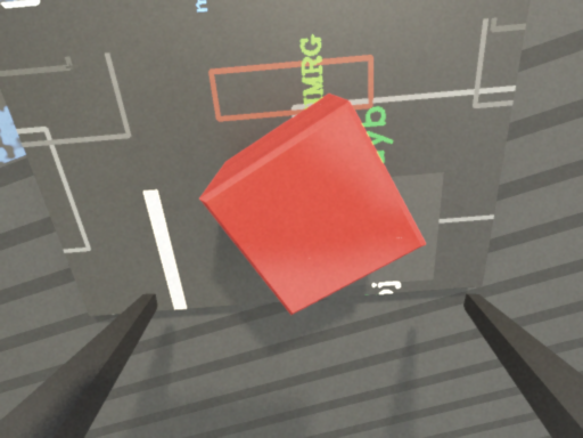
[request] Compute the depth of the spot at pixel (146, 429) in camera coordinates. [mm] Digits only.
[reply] 189
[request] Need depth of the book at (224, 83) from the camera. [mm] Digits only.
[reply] 110
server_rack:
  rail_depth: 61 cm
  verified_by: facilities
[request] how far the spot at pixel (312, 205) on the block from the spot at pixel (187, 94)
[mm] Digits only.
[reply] 63
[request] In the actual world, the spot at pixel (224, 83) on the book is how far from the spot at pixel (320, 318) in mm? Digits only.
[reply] 111
